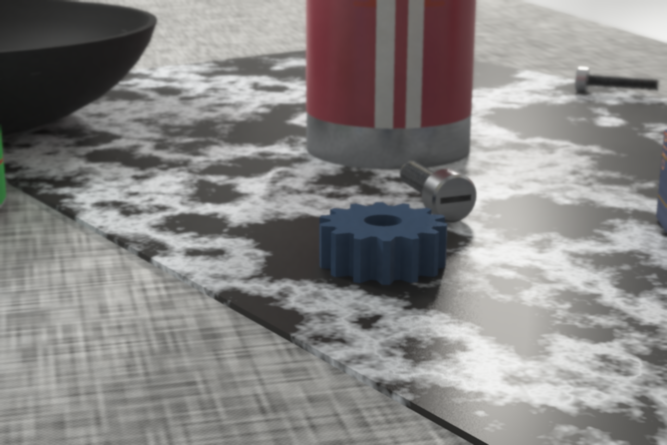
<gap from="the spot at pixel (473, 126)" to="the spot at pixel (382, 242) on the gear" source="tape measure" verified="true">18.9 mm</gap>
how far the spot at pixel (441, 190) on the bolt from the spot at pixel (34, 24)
27.6 centimetres
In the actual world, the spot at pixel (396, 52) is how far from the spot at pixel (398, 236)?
11.5 centimetres
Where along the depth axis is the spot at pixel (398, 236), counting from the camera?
29.8 centimetres
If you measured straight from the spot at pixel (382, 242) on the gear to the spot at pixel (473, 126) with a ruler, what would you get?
I think there's been a mix-up: it looks like 18.9 centimetres, not 18.9 mm.
